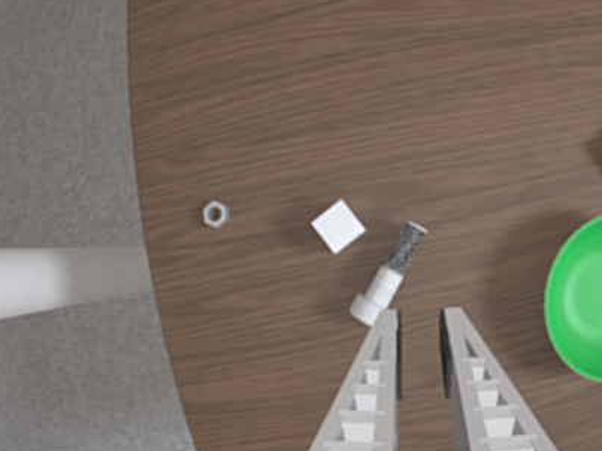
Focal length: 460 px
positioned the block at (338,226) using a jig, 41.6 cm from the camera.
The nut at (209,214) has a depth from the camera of 46.7 cm.
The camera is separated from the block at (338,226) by 41.6 cm.
